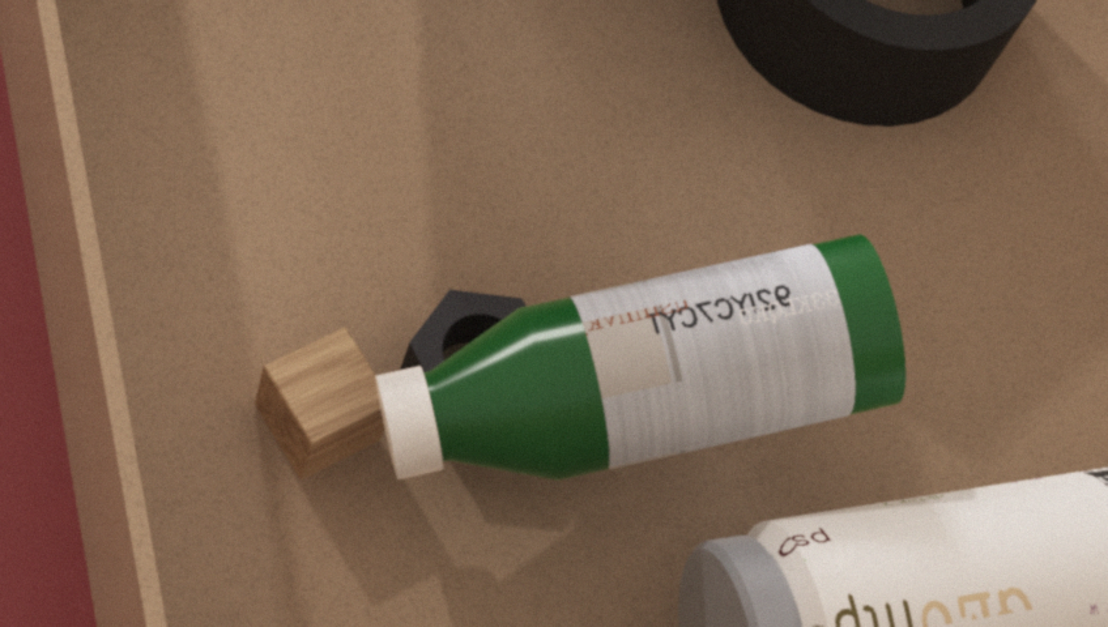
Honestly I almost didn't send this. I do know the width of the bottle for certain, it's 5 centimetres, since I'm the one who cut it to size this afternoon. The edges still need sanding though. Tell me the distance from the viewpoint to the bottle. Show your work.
Real size = 5.0 cm (given)
Edge pixels: (622, 284), (660, 458)
Size in the image = √((660 - 622)² + (458 - 284)²) = 178 px
Focal length ≈ 2440 px
Depth = focal length × real size / size in the image = 2440 × 5.0 / 178 = 68.5 cm
